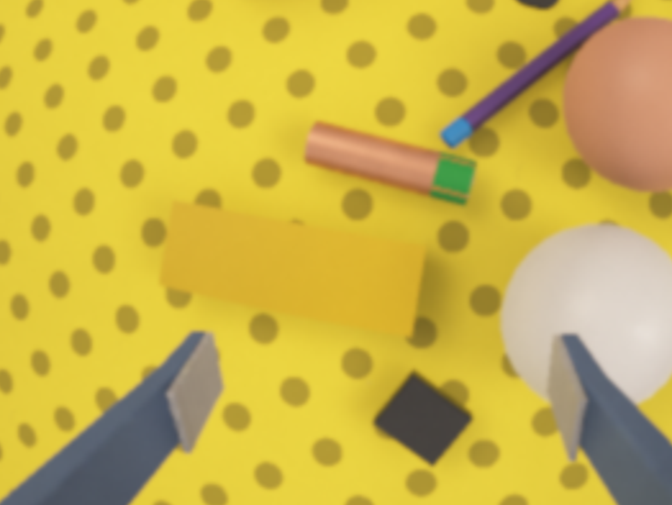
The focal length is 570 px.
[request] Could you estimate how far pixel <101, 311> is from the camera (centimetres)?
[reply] About 24.5 cm.
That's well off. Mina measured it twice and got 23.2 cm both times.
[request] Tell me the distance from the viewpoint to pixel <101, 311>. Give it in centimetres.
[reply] 23.2 cm.
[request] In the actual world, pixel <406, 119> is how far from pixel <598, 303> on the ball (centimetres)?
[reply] About 10.7 cm.
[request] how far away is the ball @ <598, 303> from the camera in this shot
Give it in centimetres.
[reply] About 14.4 cm.
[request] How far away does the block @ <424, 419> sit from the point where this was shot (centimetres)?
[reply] About 19.8 cm.
